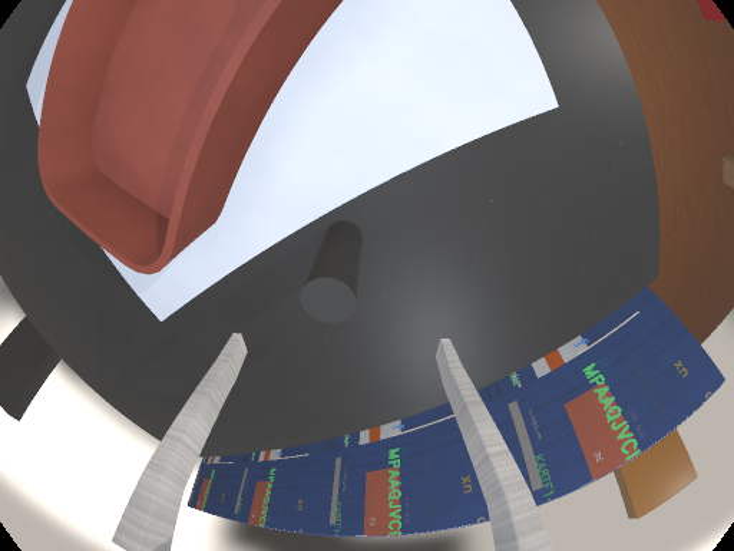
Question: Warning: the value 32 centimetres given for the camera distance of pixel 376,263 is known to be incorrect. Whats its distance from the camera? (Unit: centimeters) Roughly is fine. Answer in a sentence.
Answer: Pixel 376,263 sits about 21 centimetres away.

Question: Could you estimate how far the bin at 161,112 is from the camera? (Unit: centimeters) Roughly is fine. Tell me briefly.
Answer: Depth: 14 centimetres.

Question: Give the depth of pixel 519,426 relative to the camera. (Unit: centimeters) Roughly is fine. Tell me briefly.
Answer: Estimated at 28 centimetres.

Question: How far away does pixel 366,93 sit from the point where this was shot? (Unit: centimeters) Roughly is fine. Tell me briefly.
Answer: Looks like 15 centimetres.

